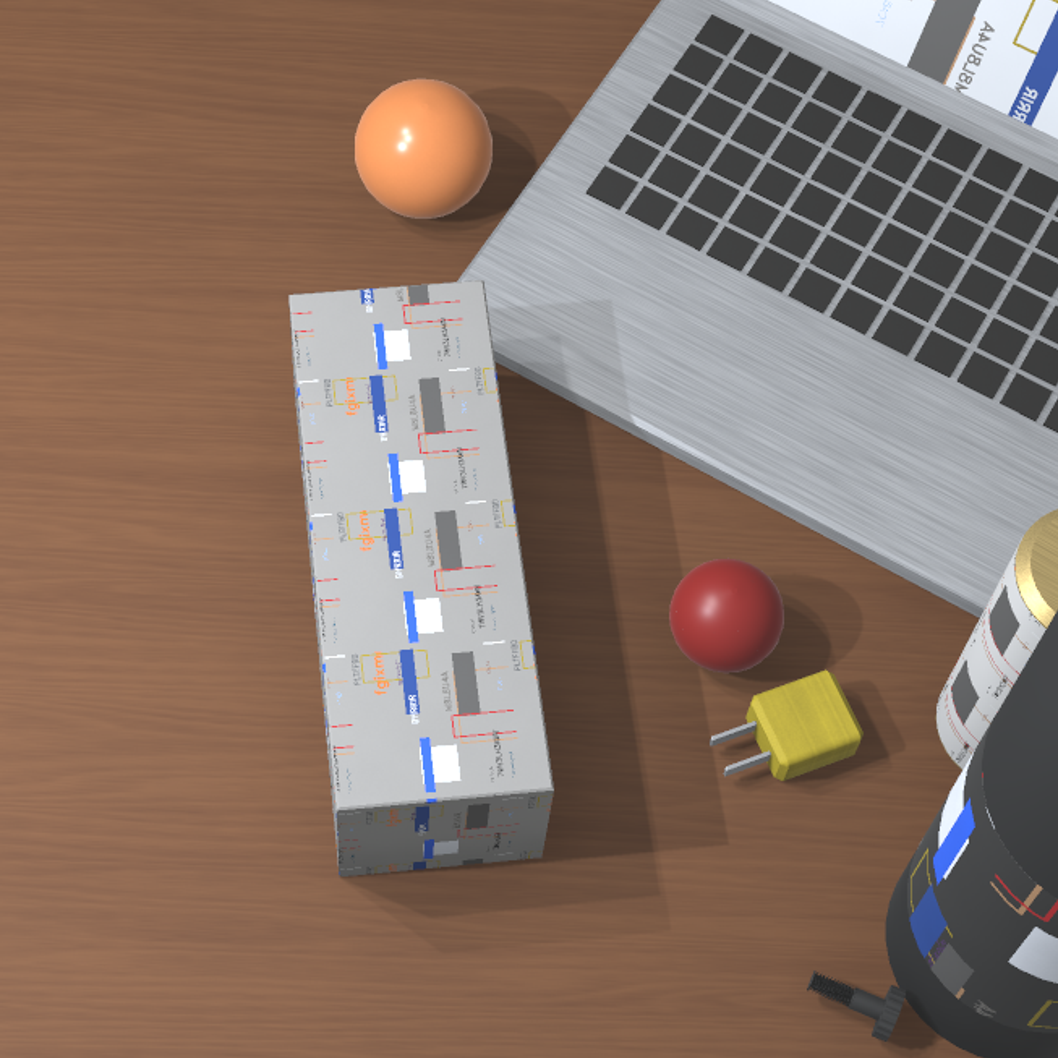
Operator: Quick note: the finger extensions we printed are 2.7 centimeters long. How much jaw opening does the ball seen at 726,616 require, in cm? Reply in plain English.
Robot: Approximately 4.2 centimeters.
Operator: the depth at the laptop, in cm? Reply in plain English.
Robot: Its depth is about 99.4 centimeters.
